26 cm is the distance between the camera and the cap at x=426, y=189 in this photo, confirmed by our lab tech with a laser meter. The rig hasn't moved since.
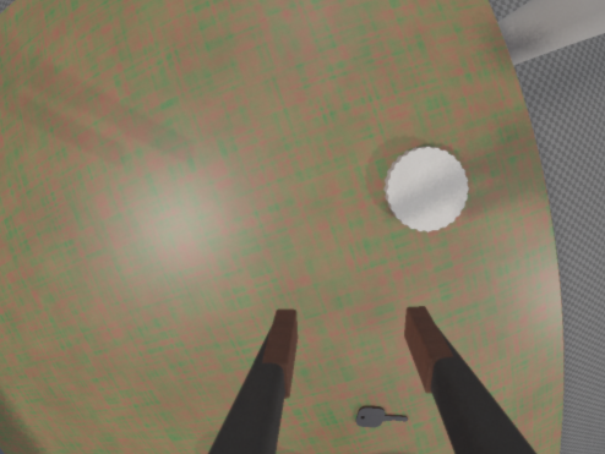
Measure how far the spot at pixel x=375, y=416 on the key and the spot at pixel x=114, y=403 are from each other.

around 28.8 cm

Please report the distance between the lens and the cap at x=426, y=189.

26 cm

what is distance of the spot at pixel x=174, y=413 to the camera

around 34.3 cm

